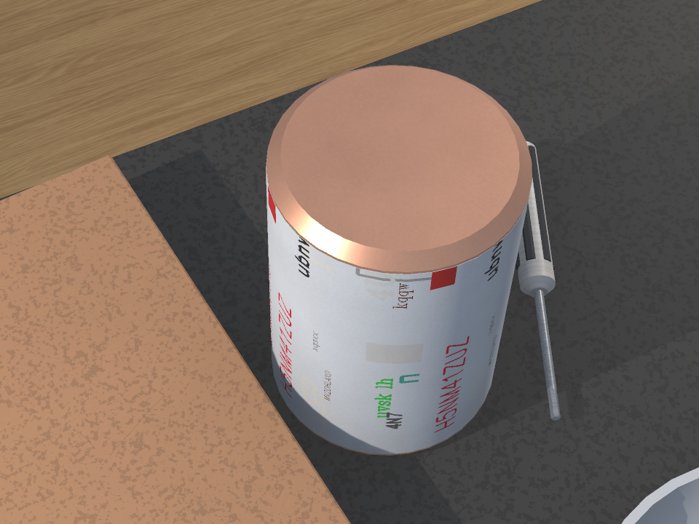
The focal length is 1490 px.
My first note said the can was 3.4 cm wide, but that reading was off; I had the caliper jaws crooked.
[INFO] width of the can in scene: 7.2 cm
